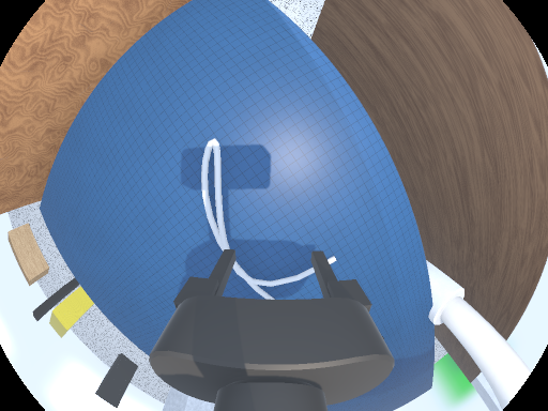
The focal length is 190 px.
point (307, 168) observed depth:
17.5 cm.
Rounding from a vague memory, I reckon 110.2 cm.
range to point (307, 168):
17.5 cm.
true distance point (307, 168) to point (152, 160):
15.9 cm.
